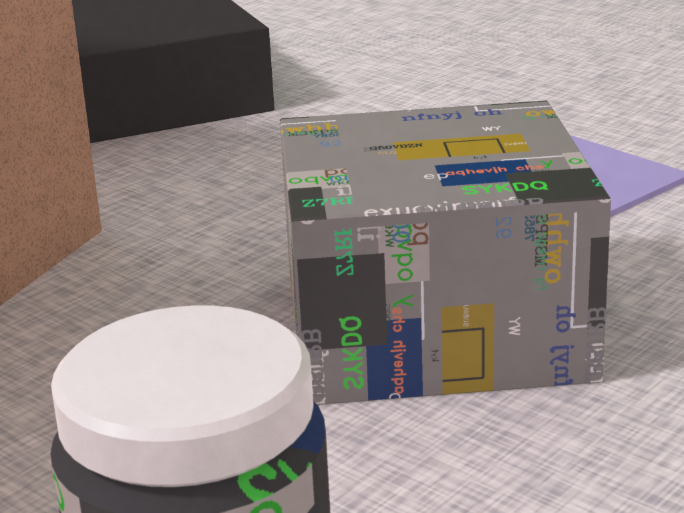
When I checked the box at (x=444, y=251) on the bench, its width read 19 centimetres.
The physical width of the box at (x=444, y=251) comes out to 19 centimetres.
